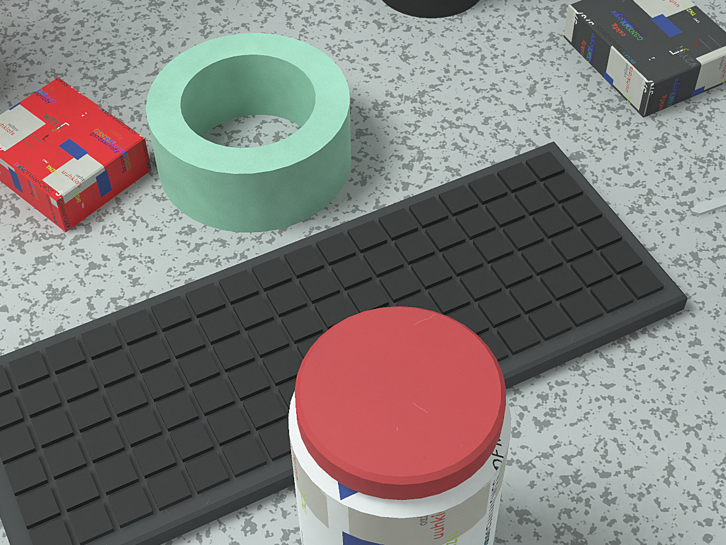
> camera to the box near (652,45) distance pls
73.8 cm
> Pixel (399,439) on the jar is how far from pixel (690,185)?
34.7 cm
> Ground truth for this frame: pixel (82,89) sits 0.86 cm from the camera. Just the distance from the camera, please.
That 0.86 cm doesn't fit this picture. I'd estimate 75.9 cm.
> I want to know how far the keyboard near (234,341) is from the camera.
61.6 cm
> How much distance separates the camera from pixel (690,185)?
70.2 cm
